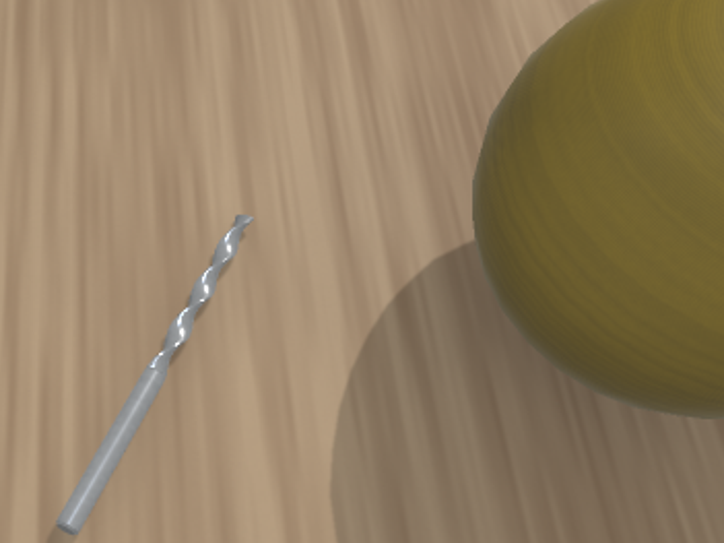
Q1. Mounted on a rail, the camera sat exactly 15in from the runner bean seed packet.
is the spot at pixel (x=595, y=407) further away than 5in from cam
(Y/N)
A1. Y.

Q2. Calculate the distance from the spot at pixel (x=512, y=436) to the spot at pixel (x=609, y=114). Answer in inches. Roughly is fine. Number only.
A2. 2

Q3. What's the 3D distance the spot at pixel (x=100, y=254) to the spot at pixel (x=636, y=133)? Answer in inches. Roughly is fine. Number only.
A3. 3

